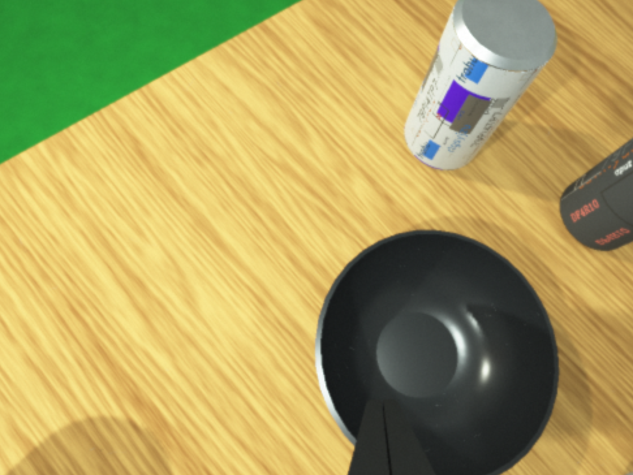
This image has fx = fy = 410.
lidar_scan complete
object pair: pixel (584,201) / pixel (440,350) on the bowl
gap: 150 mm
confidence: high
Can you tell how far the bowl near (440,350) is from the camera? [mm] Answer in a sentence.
The bowl near (440,350) is at a depth of 264 mm.
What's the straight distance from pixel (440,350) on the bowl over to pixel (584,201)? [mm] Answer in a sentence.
The direct distance between pixel (440,350) on the bowl and pixel (584,201) works out to 150 mm.
